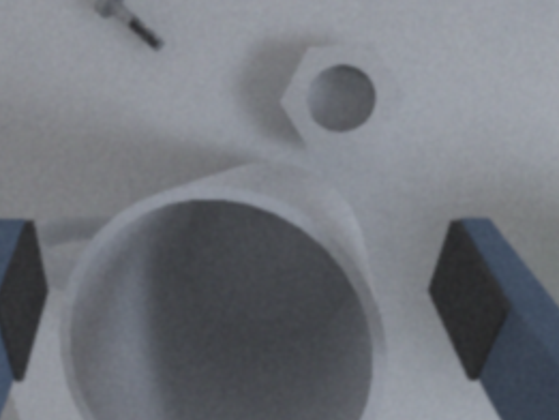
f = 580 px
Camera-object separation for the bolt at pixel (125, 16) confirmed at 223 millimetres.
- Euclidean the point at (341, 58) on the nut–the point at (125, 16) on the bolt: 88 millimetres
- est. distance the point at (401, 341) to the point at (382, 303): 17 millimetres
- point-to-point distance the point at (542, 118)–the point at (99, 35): 175 millimetres
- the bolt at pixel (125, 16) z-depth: 223 millimetres
